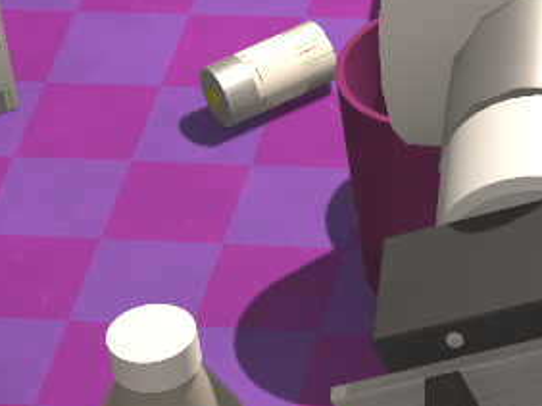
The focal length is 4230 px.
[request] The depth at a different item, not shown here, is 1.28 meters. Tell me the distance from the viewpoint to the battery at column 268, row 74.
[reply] 1.69 meters
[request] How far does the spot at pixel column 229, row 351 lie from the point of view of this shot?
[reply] 1.59 meters
